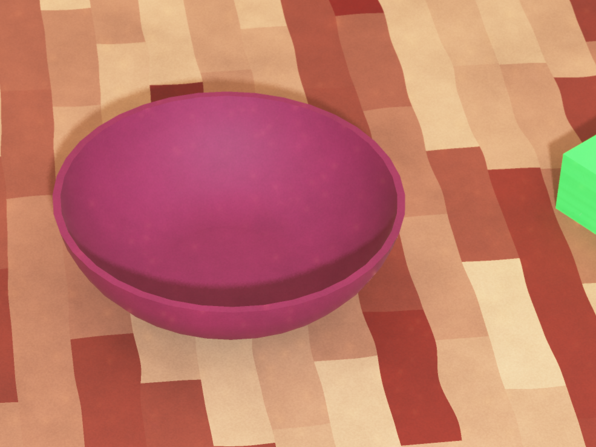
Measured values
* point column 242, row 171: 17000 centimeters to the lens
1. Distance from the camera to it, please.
About 85.3 centimeters, going by the photo. Is 17000 centimeters a typo?
